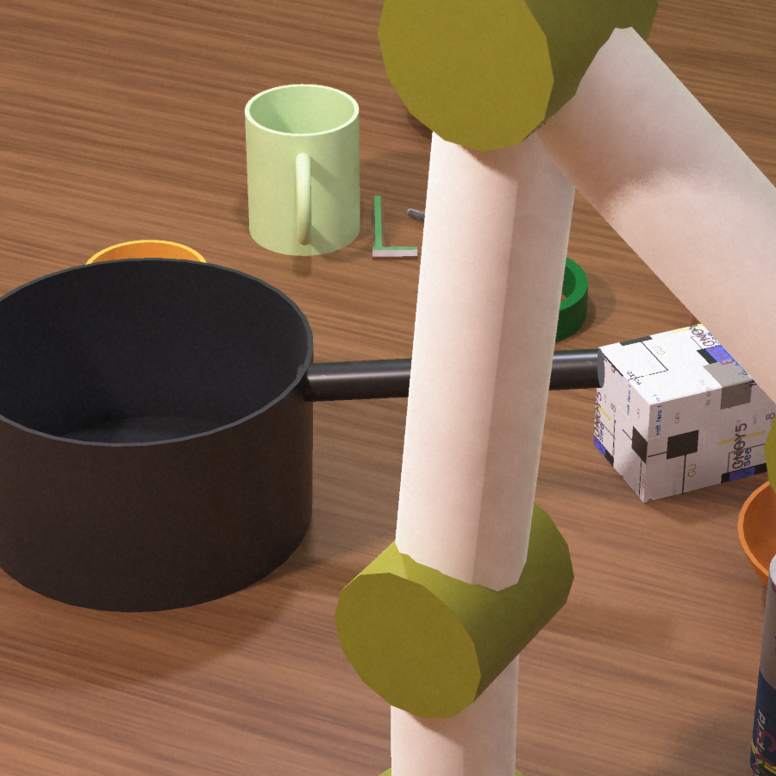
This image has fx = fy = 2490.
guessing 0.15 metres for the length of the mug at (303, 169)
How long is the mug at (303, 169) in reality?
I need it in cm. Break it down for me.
Distance from the camera: about 173.3 cm
Edge pixels: (301, 84), (303, 255)
Size in pixels = sqrt((303 - 301)^2 + (255 - 84)^2) = 171 px
Actual size = distance from the camera * size in pixels / focal length = 173.3 * 171 / 2490 = 11.9 cm
